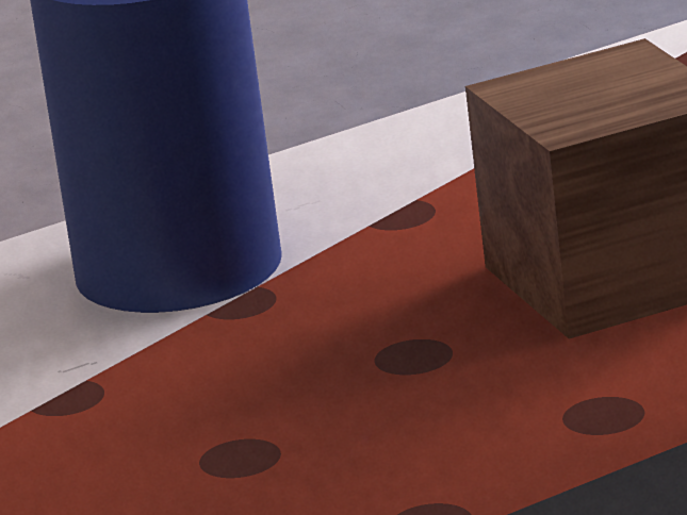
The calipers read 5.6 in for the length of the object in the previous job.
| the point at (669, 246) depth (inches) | 31.6 |
